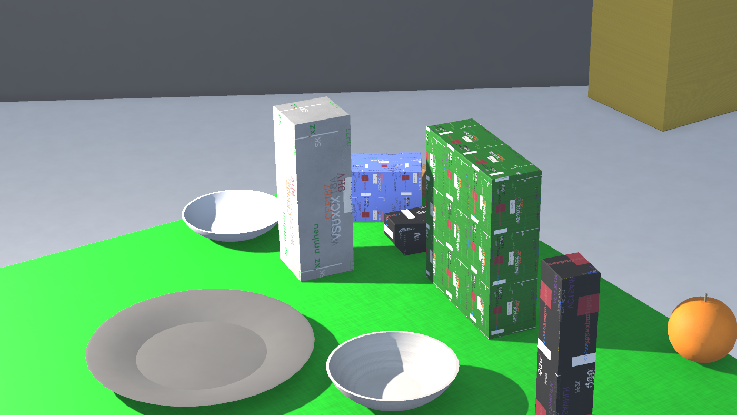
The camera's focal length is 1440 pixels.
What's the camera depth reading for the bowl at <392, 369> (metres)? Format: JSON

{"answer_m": 1.54}

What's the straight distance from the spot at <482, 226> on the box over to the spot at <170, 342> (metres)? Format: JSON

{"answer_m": 0.37}

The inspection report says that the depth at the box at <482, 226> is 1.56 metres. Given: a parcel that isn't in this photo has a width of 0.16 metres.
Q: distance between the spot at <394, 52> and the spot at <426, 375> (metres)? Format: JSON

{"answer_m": 3.29}

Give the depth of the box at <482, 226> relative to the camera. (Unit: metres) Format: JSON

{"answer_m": 1.56}

